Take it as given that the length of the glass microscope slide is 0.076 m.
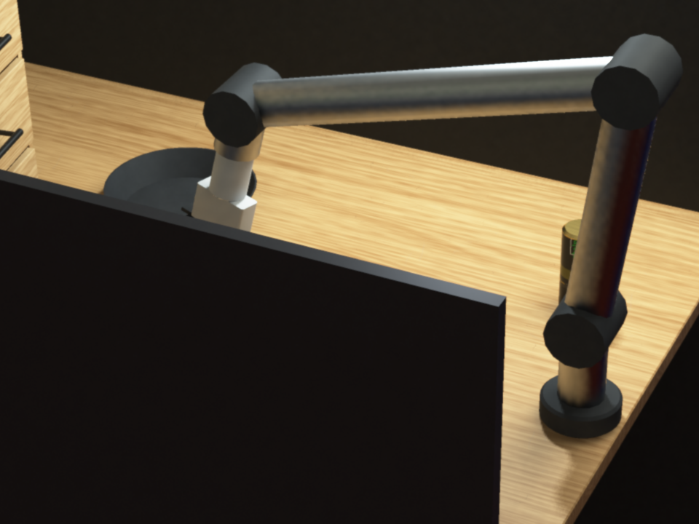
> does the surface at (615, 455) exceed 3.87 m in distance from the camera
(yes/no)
No
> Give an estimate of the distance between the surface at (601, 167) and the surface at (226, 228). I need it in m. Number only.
0.52
